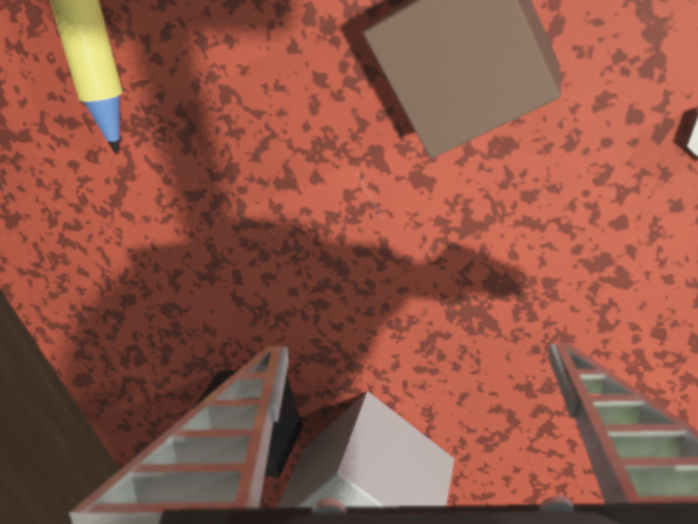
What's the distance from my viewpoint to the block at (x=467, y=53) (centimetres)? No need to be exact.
18cm.
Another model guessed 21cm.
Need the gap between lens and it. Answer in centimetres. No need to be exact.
18cm.
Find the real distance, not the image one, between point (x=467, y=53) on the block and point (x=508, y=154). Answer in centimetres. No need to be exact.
5cm.
